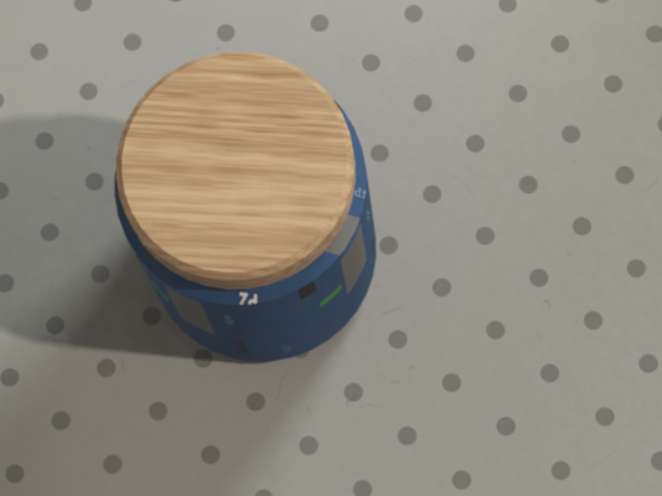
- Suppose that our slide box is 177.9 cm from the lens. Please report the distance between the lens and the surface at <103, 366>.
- 80.1 cm
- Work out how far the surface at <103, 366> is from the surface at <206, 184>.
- 12.3 cm
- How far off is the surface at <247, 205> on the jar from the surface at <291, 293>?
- 3.2 cm
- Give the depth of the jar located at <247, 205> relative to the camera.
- 69.8 cm
